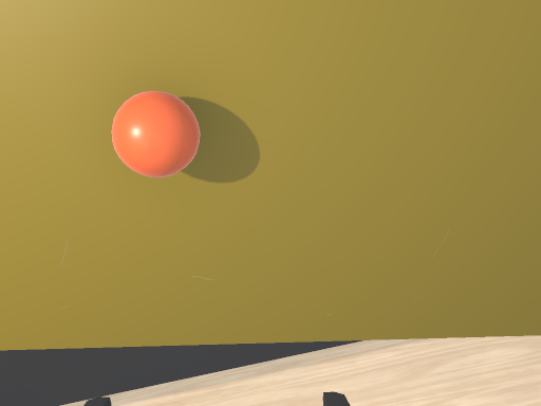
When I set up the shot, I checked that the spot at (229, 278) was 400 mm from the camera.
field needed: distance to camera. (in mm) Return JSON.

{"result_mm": 400}

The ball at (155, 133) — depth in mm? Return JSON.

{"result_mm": 283}

